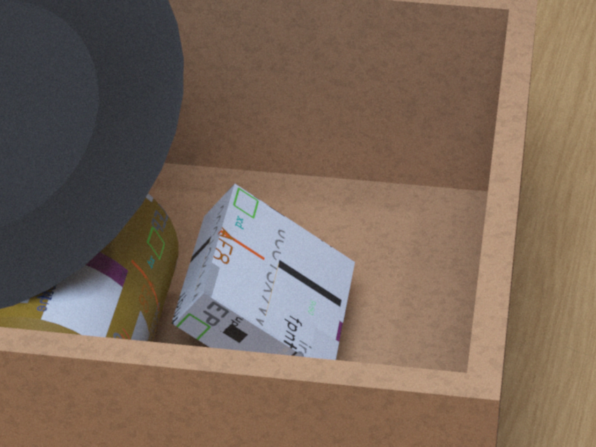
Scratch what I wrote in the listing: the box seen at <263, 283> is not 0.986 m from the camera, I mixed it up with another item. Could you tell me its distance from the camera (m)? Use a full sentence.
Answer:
The camera sees the box seen at <263, 283> at a depth of 0.893 m.
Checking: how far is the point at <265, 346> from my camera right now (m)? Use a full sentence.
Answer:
The camera sees the point at <265, 346> at a depth of 0.879 m.
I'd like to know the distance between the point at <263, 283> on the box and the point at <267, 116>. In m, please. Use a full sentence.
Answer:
The 3D distance between the point at <263, 283> on the box and the point at <267, 116> comes to 0.154 m.
